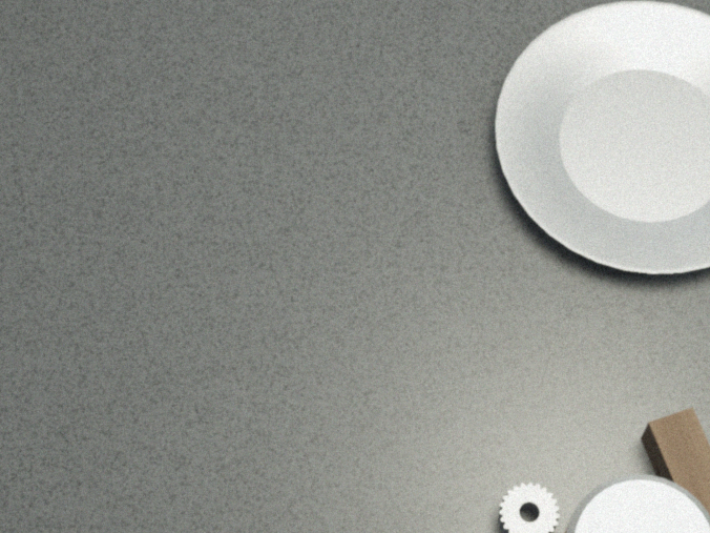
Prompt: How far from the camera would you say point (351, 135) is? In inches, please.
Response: 36.2 inches

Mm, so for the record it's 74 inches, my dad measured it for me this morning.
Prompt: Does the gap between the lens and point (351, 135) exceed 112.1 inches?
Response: No

